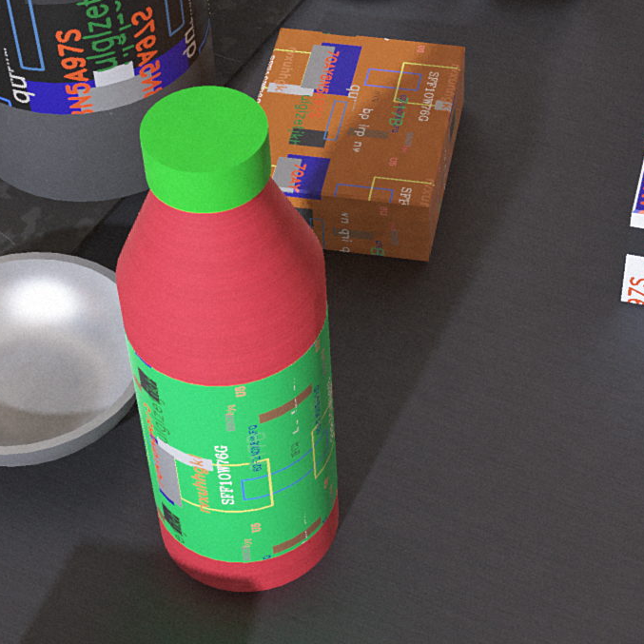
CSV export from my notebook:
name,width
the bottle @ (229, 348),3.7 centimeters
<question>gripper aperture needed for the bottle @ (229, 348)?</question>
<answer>3.7 centimeters</answer>
